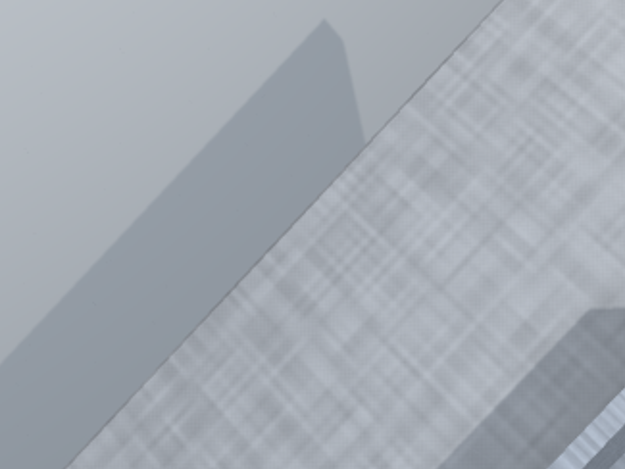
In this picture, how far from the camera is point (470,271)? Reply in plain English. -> About 28 centimeters from the camera.
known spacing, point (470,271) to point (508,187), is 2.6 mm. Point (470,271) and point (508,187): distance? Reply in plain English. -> I think there's been a mix-up: it looks like 2.6 centimeters, not 2.6 mm.
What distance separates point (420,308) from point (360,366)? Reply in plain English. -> That's roughly 2.3 centimeters.
